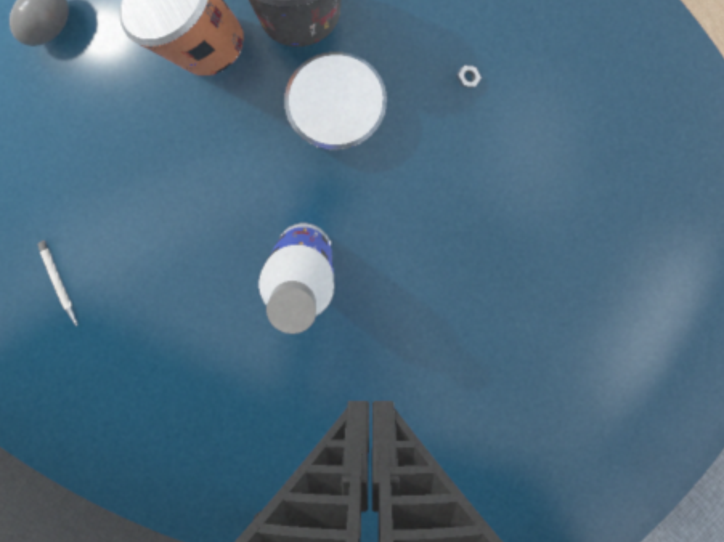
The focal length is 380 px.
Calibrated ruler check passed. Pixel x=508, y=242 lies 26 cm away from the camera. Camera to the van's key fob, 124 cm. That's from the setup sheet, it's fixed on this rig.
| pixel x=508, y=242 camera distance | 26 cm |
